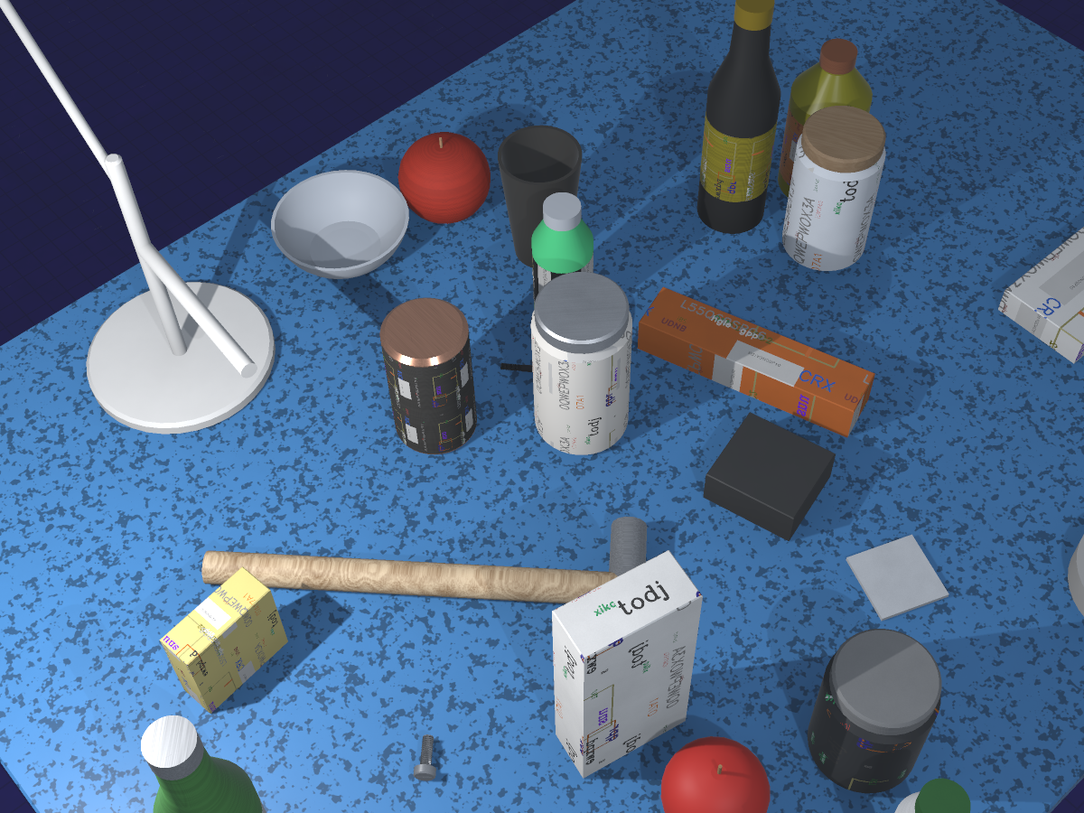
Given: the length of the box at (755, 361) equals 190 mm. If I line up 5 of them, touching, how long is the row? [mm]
950
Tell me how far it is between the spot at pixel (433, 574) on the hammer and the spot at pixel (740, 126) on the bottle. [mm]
439
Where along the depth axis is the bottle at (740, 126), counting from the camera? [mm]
1194
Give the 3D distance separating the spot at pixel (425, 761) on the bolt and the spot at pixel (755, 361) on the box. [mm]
405
